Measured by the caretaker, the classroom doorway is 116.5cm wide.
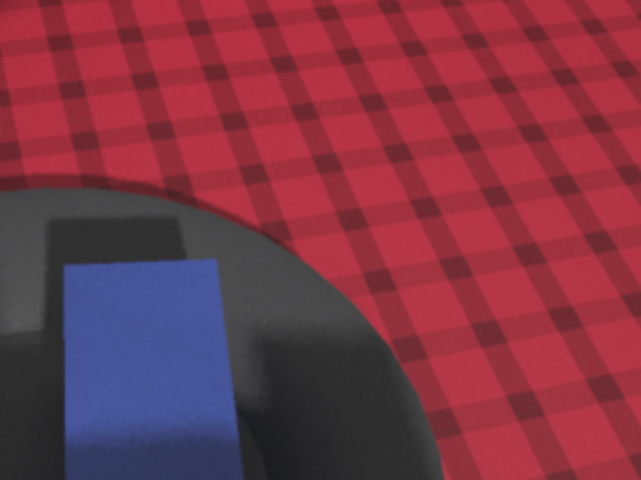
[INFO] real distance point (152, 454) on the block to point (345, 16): 20.4cm
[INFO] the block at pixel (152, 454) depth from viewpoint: 19.7cm
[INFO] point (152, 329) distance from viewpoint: 21.5cm
